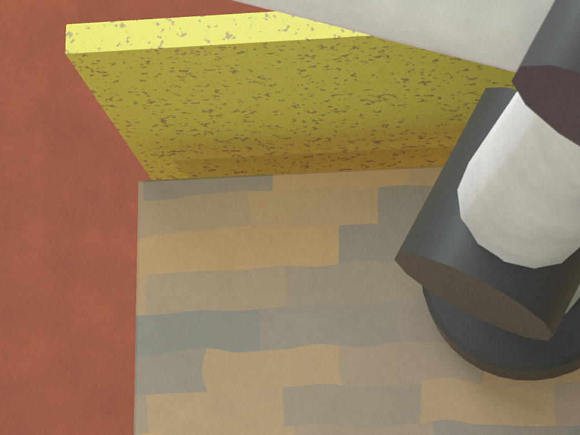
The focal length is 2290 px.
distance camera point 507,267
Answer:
134.1 cm
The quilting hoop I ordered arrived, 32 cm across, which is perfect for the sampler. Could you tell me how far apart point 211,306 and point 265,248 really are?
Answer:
5.5 cm
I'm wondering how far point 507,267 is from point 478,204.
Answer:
6.2 cm
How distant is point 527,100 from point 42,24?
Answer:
154.5 cm
